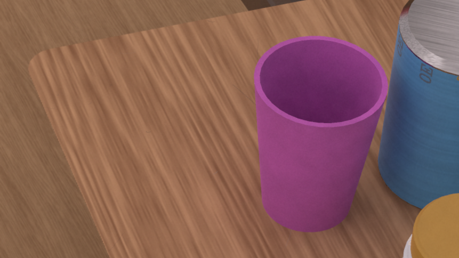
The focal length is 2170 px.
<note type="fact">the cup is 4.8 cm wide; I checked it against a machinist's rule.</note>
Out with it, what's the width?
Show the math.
Real span ≈ 4.8 cm (given)
Answer: 4.8 cm
